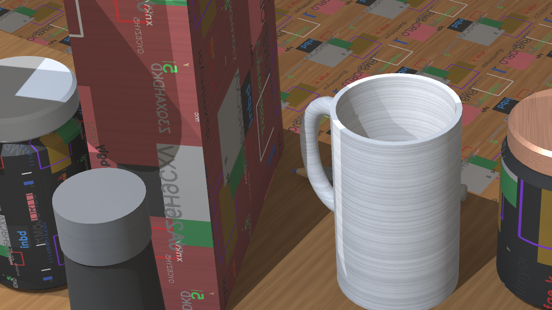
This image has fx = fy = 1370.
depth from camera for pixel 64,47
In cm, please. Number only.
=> 226.4
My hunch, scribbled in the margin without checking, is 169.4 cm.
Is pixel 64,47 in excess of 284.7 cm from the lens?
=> No.
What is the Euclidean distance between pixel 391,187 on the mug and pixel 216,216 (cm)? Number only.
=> 9.2
